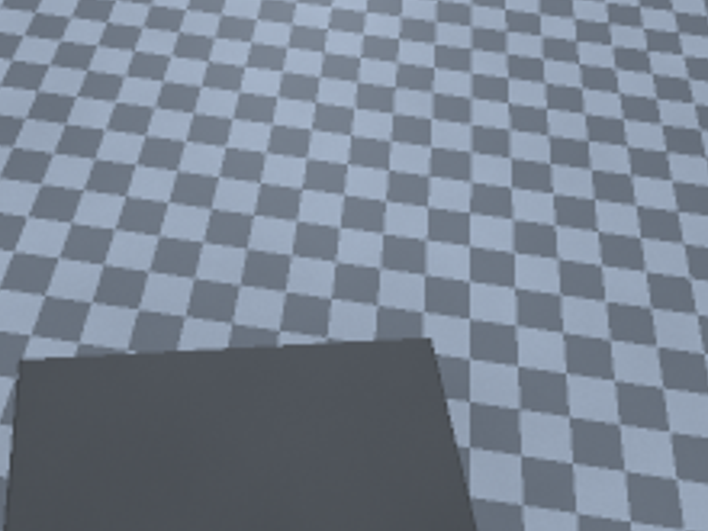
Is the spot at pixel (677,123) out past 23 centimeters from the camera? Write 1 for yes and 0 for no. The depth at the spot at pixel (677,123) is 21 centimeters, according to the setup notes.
0
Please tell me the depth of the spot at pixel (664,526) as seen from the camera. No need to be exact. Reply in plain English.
14 centimeters.
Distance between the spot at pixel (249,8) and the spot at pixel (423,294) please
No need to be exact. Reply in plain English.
11 centimeters
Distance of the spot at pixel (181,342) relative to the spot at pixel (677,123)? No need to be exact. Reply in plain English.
It comes to 15 centimeters.
